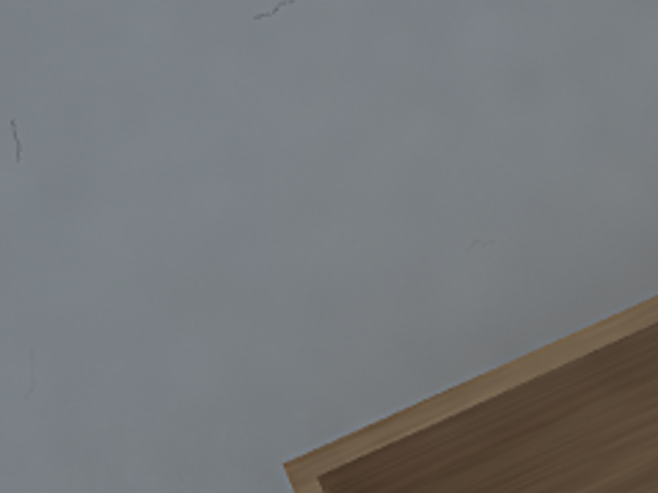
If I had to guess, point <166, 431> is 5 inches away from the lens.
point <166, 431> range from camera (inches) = 9
